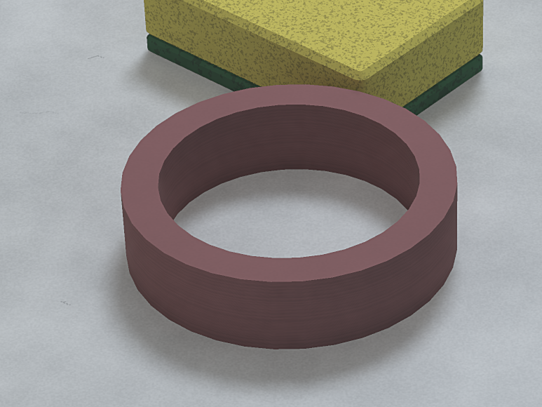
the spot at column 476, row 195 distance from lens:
0.81 meters
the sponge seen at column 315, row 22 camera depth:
0.84 meters
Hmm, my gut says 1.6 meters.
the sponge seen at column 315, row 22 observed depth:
0.84 meters
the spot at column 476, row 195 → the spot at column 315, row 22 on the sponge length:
0.08 meters
